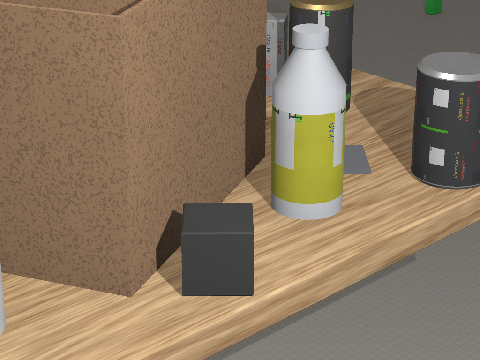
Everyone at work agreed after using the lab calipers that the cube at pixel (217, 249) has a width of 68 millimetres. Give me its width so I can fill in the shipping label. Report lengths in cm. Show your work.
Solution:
Real size = 6.8 cm (as stated)
So the width is 6.8 cm.
